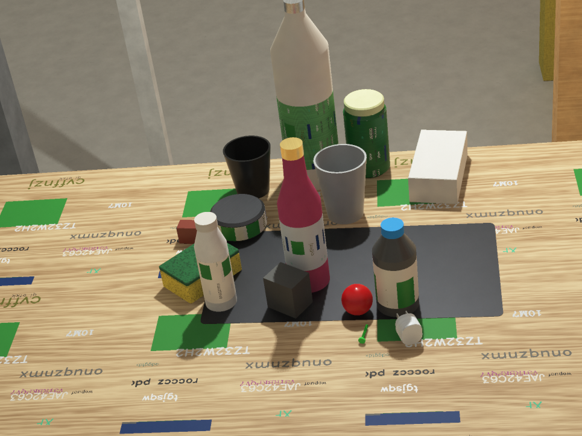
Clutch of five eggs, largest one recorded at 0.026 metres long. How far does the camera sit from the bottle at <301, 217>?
approximately 1.51 metres

